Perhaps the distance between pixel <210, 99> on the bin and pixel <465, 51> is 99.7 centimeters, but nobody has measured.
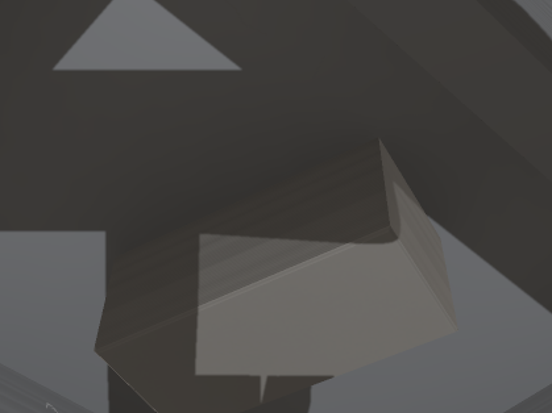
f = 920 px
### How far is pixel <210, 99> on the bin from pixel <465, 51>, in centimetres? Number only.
9.6

